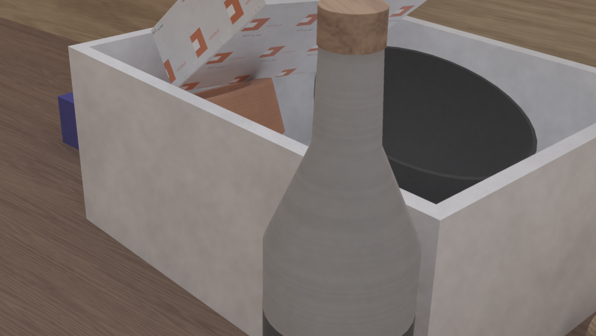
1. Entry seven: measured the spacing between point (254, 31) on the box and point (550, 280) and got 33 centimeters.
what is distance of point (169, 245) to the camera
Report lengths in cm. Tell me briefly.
Depth: 77.6 centimeters.
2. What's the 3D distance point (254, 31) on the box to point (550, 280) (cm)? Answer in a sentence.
It comes to 33 centimeters.
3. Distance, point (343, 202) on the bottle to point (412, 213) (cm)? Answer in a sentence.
It comes to 12.8 centimeters.
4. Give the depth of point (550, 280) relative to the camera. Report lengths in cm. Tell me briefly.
66.4 centimeters.
